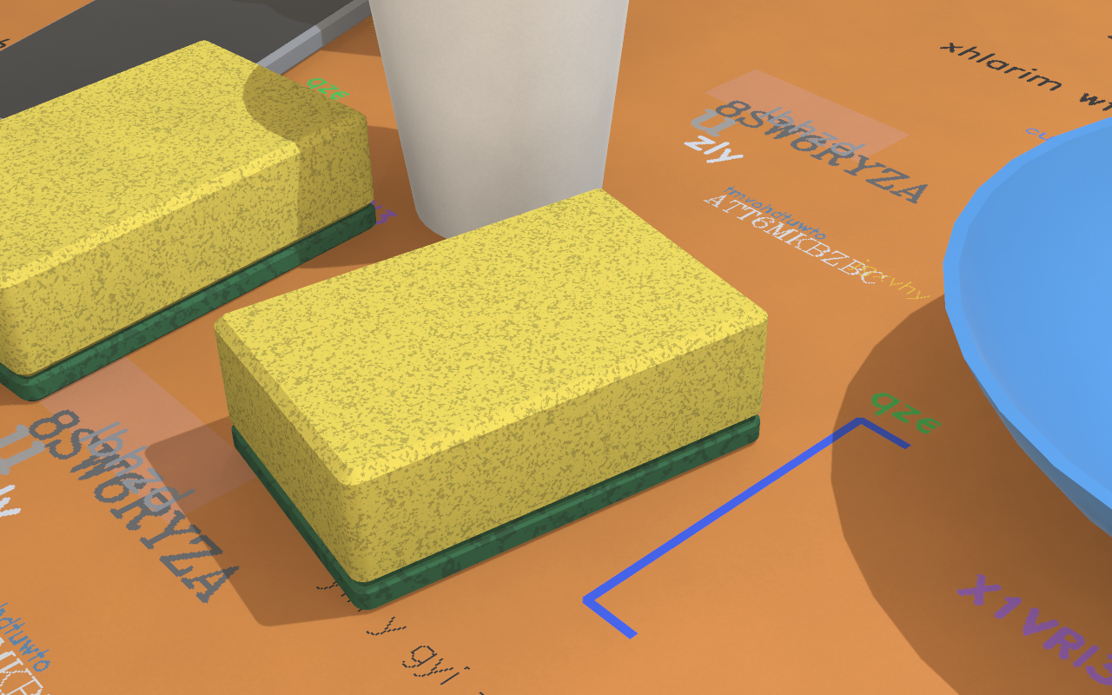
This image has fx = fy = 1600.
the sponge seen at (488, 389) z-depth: 29.3 centimeters
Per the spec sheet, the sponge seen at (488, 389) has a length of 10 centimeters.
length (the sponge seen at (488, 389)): 10 centimeters
